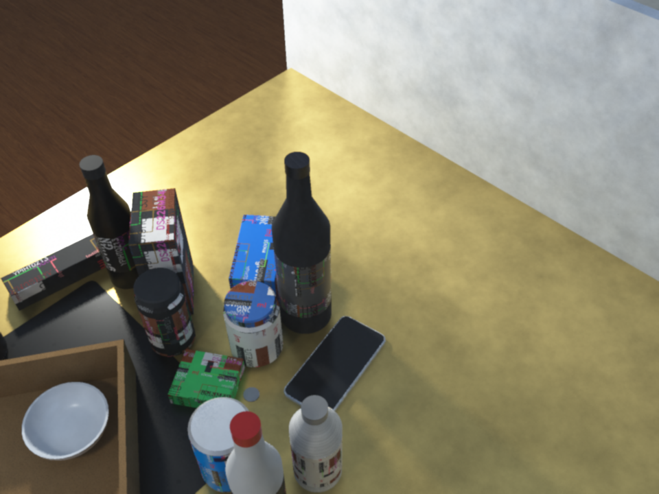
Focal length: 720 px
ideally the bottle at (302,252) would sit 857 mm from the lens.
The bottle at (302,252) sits 901 mm from the camera.
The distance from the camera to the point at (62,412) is 947 mm.
